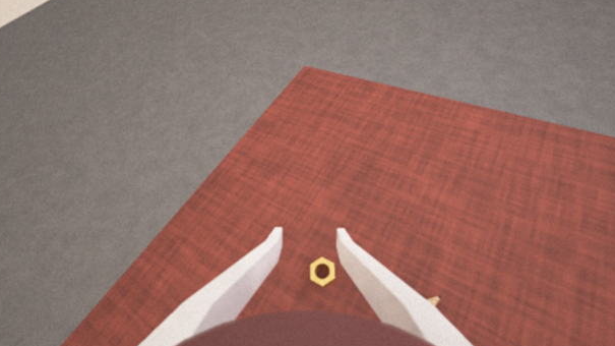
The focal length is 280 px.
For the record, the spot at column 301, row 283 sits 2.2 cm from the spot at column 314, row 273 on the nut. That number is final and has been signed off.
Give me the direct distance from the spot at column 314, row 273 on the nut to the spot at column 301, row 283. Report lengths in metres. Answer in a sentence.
Taking depth into account, the spot at column 314, row 273 on the nut and the spot at column 301, row 283 are 0.022 m apart.
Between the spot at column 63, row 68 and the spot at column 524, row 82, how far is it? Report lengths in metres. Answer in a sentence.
The straight-line distance between the spot at column 524, row 82 and the spot at column 63, row 68 is 3.892 m.
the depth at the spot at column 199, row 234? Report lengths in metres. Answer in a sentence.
Along the camera's viewing axis, the spot at column 199, row 234 is 0.348 m out.
